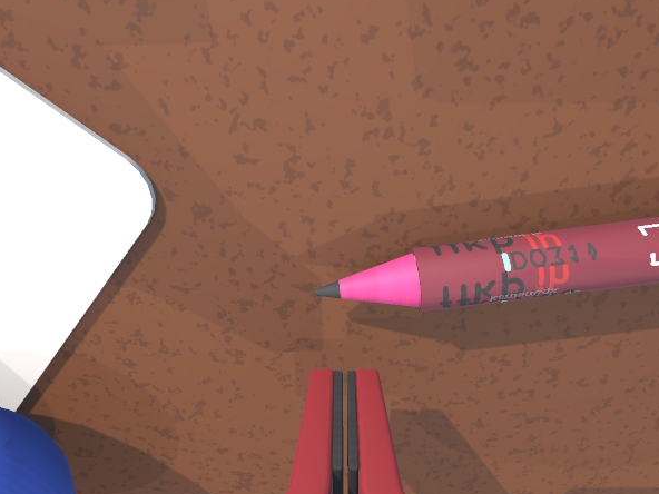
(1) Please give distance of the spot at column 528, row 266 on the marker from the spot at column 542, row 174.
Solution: 2.2 cm
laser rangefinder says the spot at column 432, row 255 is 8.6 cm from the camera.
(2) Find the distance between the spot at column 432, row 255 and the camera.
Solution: 8.6 cm
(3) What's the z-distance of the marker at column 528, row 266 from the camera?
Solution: 8.2 cm
